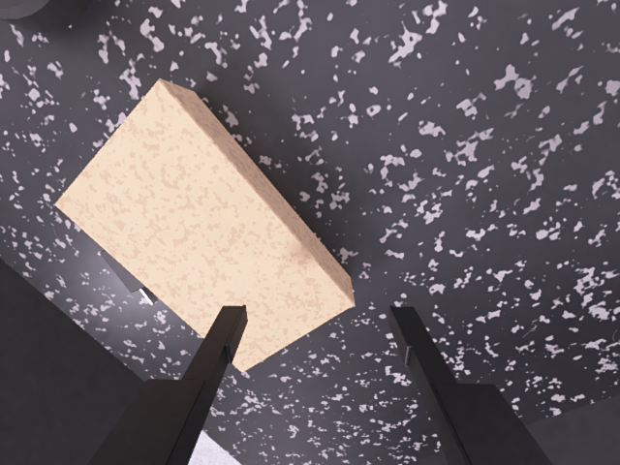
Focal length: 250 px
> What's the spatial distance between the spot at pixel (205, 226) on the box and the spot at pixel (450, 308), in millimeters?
A string stretched from the spot at pixel (205, 226) on the box to the spot at pixel (450, 308) would measure 184 millimeters.
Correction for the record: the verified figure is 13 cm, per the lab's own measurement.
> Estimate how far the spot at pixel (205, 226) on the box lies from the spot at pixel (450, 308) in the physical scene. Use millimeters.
As the crow flies, the spot at pixel (205, 226) on the box to the spot at pixel (450, 308) is 130 millimeters.
